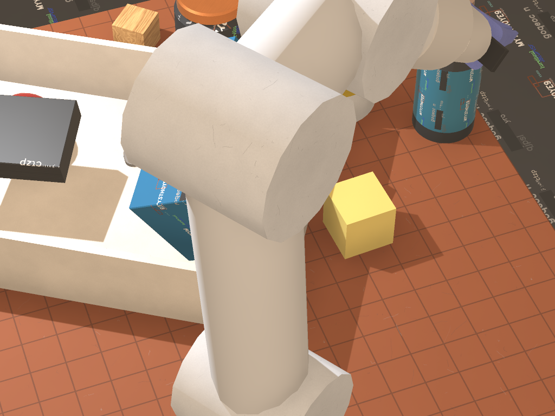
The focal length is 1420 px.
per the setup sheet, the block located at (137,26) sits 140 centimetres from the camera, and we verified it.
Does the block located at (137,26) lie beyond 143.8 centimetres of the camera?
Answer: No
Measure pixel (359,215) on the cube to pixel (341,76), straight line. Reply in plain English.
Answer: 42.9 centimetres
